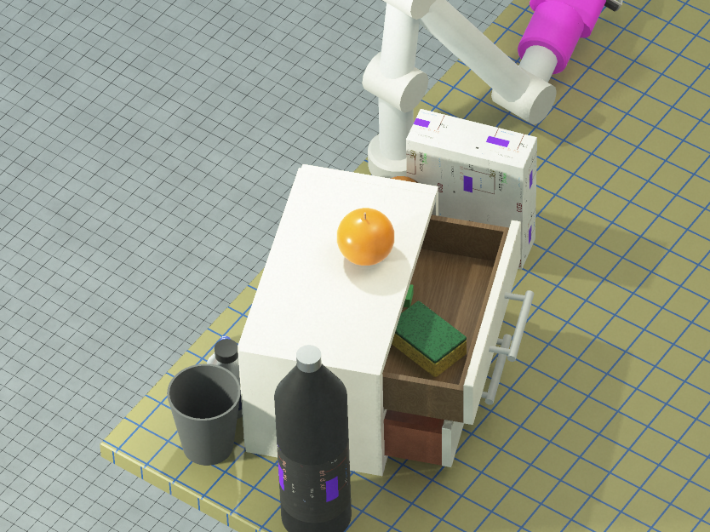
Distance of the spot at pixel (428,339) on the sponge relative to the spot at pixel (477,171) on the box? About 0.27 meters.
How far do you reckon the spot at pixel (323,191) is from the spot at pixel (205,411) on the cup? They're about 0.32 meters apart.
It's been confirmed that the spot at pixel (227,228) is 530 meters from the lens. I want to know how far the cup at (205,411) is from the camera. Estimated at 5 meters.
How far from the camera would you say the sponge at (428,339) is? The sponge at (428,339) sits about 4.92 meters away.
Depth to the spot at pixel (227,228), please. About 6.33 meters, going by the photo. Is 530 meters a typo?
